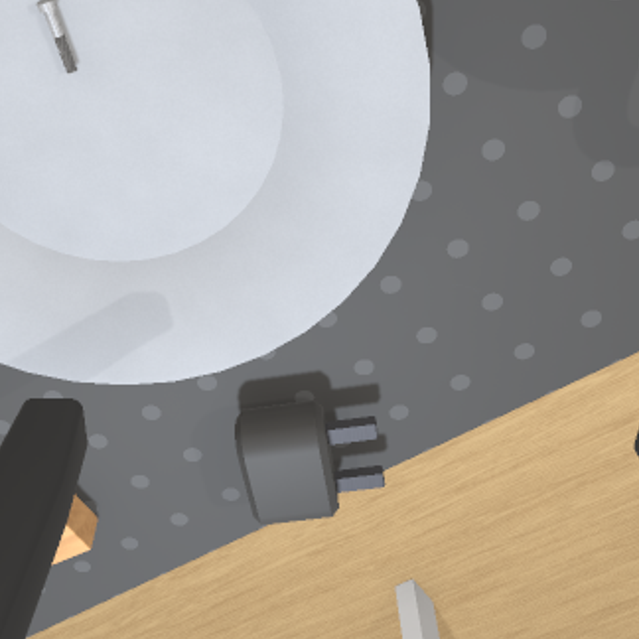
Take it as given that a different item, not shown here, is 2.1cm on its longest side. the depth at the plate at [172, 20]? 20.6cm.
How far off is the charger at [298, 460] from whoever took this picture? 27.2cm from the camera.
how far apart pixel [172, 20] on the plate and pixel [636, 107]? Close to 12.6cm.
